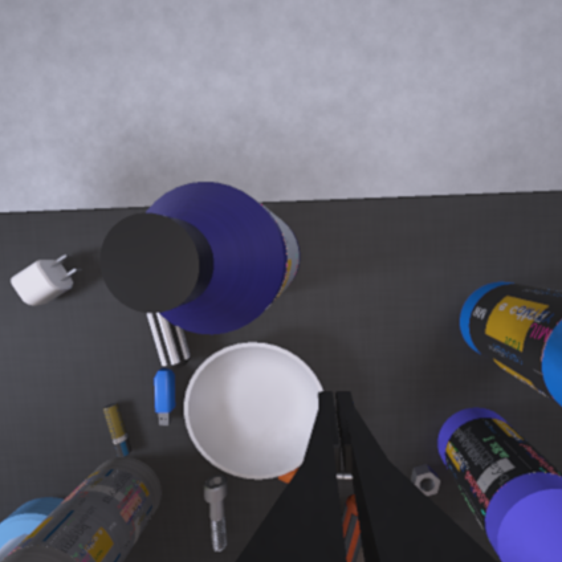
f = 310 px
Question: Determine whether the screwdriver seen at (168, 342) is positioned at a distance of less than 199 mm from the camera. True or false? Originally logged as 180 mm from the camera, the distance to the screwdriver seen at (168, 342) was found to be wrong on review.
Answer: false

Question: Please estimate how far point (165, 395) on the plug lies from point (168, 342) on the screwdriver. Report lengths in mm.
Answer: 48 mm

